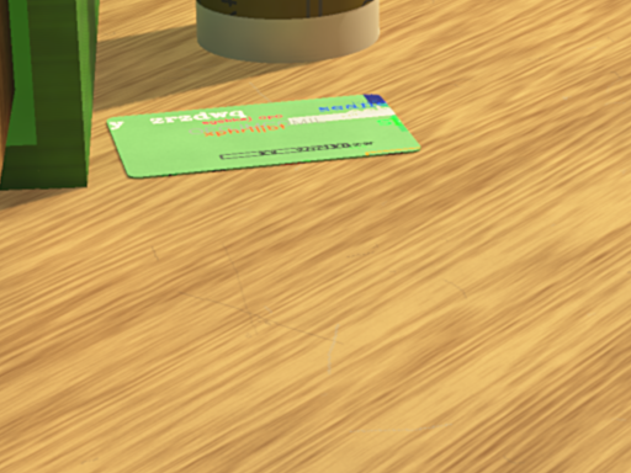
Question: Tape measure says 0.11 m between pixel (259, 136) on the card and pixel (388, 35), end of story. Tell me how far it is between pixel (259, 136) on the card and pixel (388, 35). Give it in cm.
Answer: I'll go with the given 11 centimetres.

